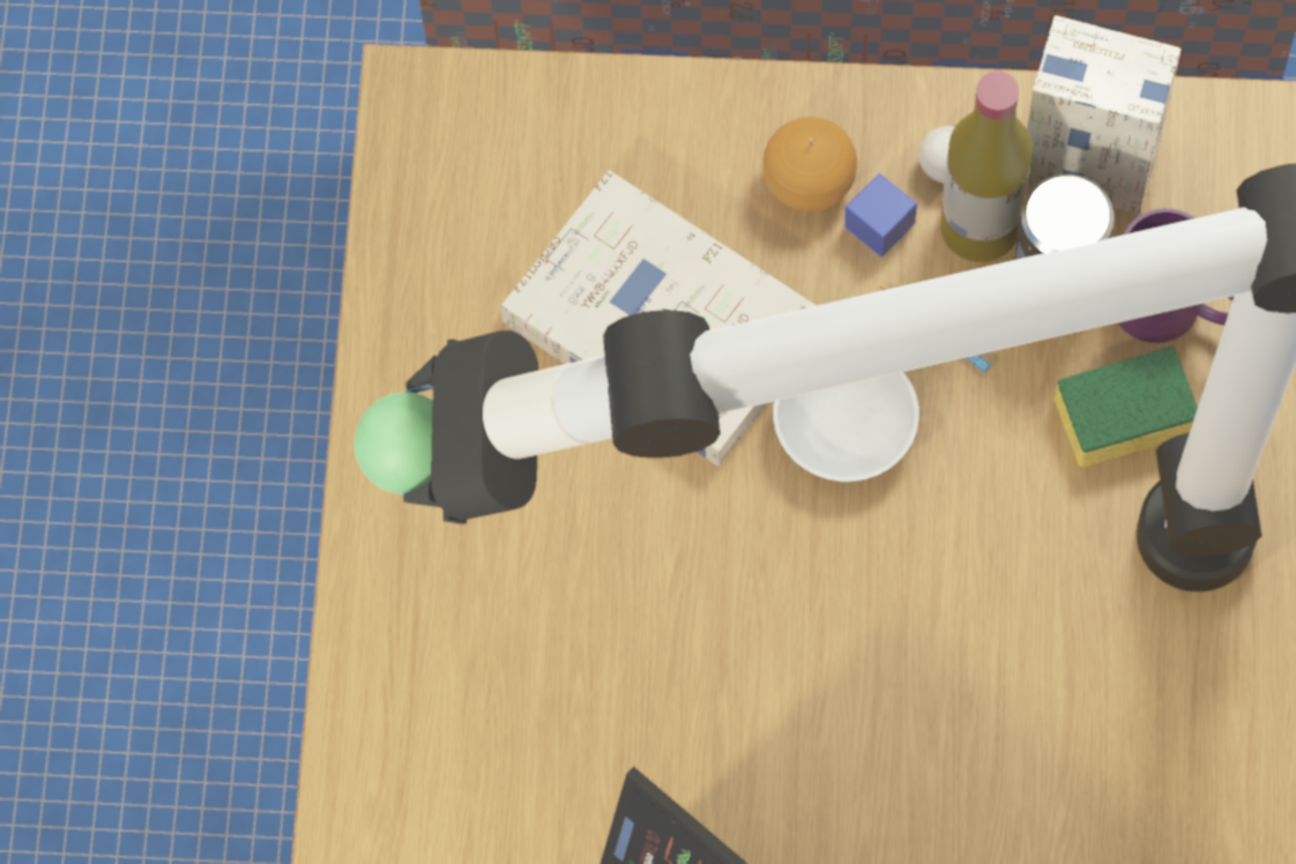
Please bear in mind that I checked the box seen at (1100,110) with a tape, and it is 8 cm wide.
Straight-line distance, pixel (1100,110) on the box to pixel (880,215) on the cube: 16 cm.
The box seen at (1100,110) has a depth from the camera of 250 cm.
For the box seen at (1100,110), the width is 8 cm.
